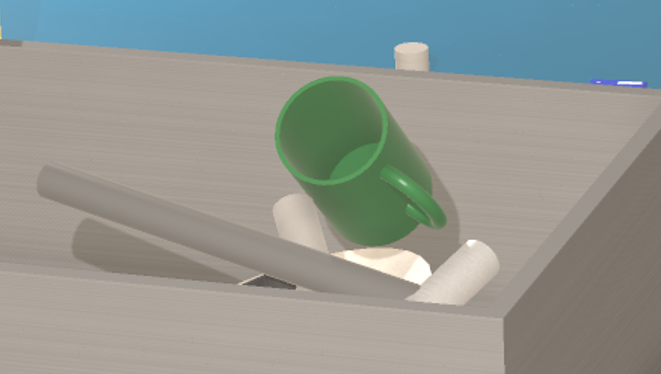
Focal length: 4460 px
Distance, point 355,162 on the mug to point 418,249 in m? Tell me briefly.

It's about 0.15 meters.

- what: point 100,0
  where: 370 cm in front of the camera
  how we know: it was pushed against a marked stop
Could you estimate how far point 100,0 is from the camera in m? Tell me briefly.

3.7 meters from the camera.

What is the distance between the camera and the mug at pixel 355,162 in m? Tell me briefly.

That's 2.87 meters.

